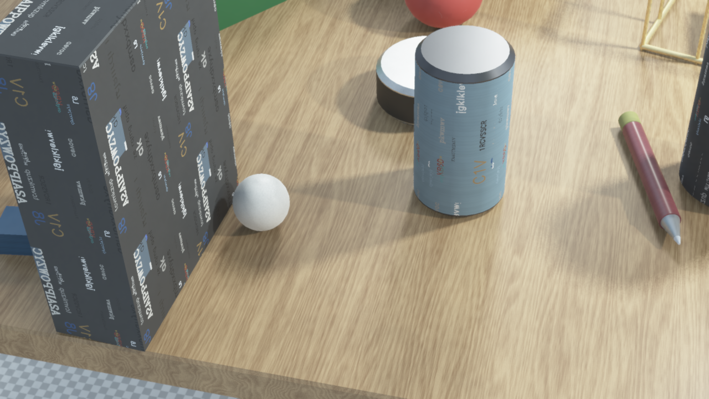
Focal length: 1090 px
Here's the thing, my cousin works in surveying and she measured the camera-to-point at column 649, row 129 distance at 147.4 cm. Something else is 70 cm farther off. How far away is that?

217.4 cm

